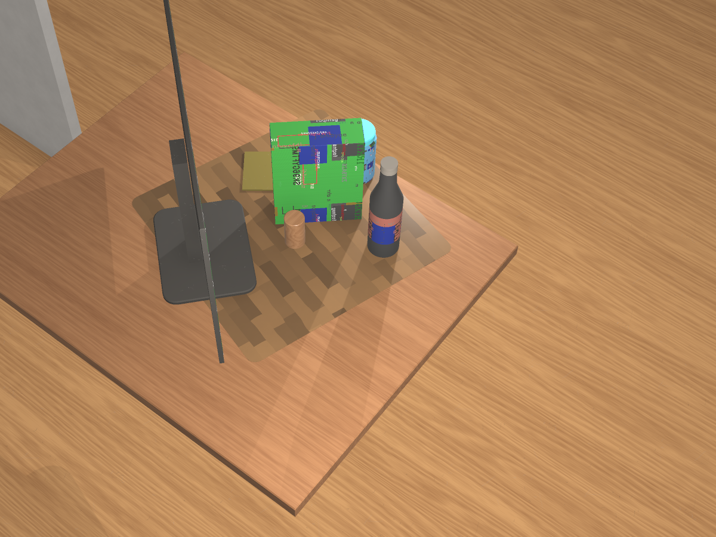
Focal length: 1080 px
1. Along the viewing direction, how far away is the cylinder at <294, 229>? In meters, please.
1.96
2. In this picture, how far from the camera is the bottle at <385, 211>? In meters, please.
1.89
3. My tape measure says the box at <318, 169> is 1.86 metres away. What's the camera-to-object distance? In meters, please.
1.86
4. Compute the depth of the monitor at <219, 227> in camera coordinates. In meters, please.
1.95
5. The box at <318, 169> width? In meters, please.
0.16
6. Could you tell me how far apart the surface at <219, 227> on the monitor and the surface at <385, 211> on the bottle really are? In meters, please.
0.32
